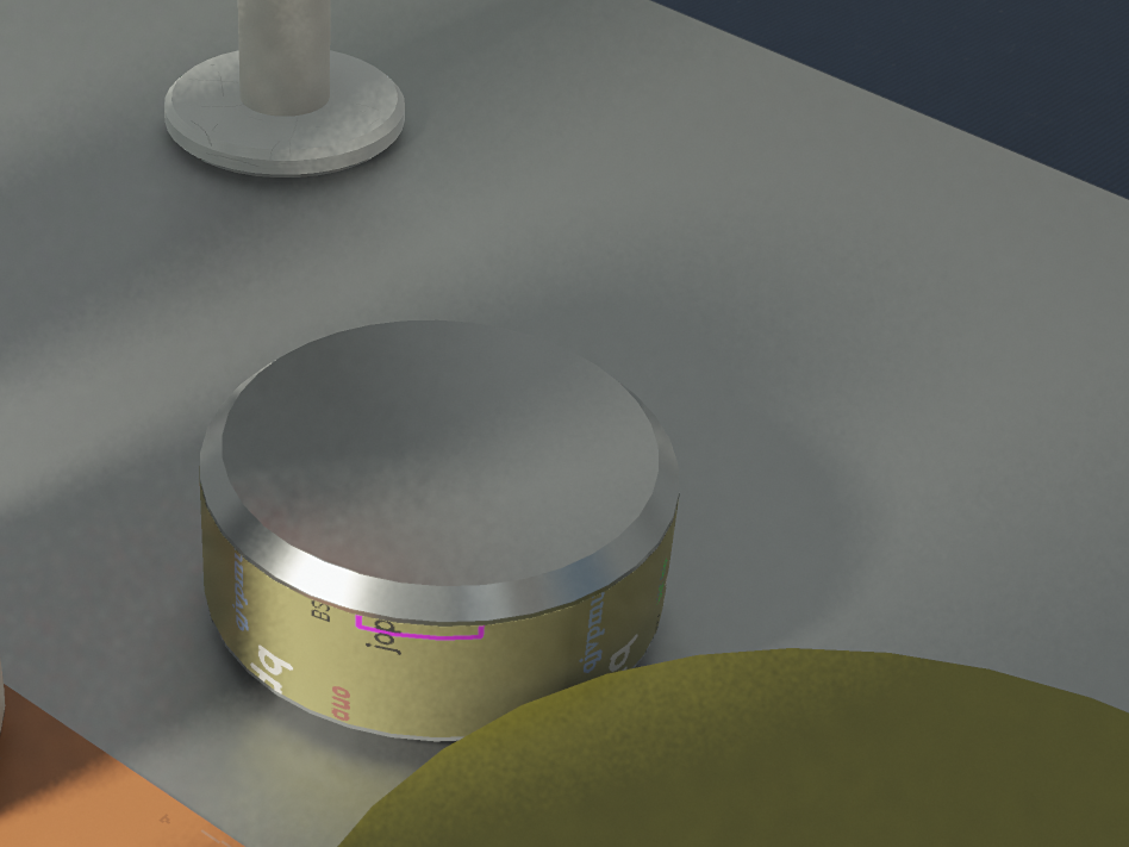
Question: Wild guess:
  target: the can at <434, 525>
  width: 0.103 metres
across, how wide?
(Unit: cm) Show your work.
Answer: Depth ~ 32.8 cm
Edge pixels: (201, 530), (673, 530)
Apparent size = 673 - 201 = 472 px
Focal length ~ 1920 px
Actual size = depth * apparent size / focal length = 32.8 * 472 / 1920 = 8.1 cm
